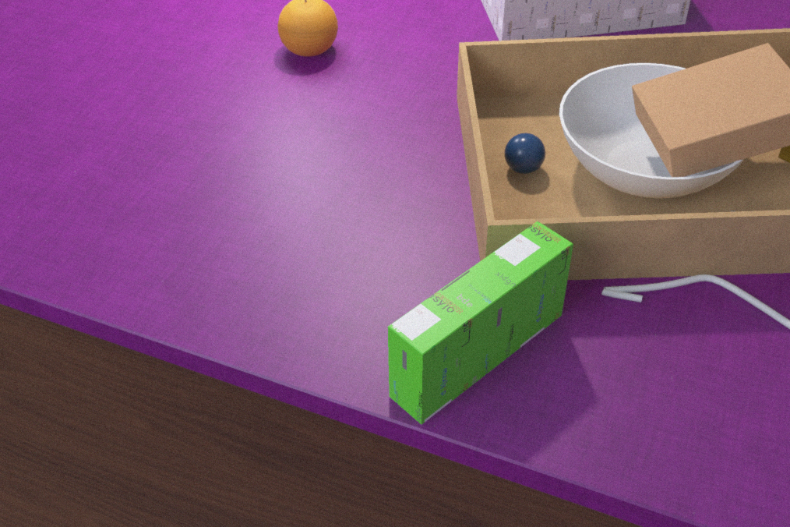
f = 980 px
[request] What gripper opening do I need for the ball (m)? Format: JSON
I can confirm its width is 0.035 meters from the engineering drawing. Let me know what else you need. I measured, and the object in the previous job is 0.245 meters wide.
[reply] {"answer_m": 0.035}
